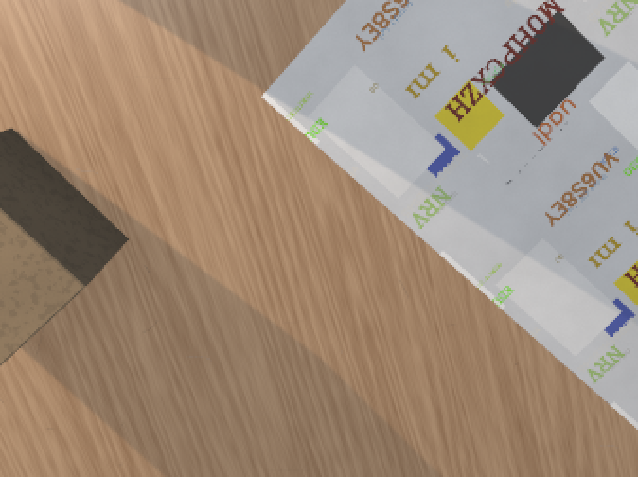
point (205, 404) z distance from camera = 45.9 centimetres.
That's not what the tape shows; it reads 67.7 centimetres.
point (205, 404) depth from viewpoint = 67.7 centimetres.
